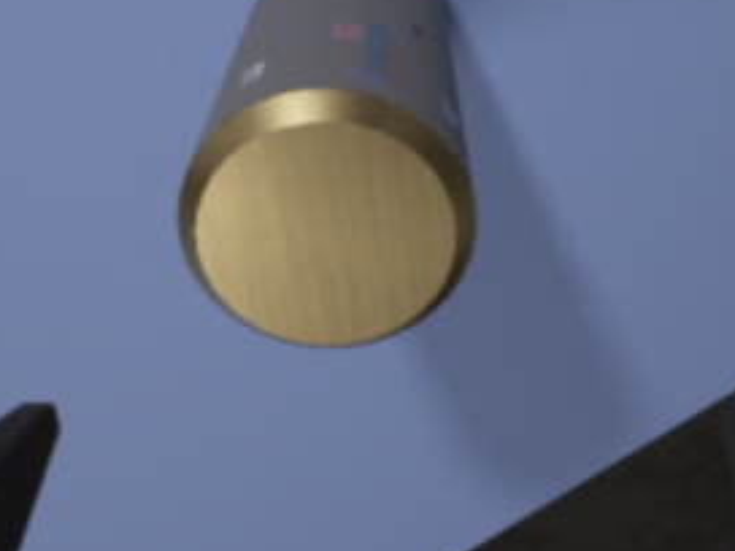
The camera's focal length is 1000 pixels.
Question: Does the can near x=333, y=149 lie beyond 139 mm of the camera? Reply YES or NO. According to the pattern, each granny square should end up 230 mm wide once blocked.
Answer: YES.

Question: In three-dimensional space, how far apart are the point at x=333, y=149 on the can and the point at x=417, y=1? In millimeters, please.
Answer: 76 mm.

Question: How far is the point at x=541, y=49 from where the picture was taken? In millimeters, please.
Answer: 295 mm.

